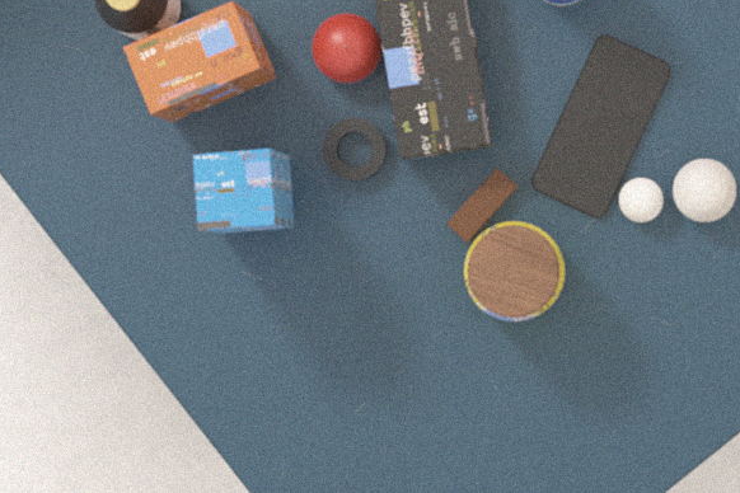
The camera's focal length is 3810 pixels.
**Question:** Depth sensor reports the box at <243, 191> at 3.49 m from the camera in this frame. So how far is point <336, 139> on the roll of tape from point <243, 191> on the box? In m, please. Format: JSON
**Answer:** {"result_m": 0.22}

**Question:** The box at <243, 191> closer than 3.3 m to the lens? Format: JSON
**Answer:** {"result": false}

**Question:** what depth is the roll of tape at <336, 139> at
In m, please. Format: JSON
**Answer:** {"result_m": 3.69}

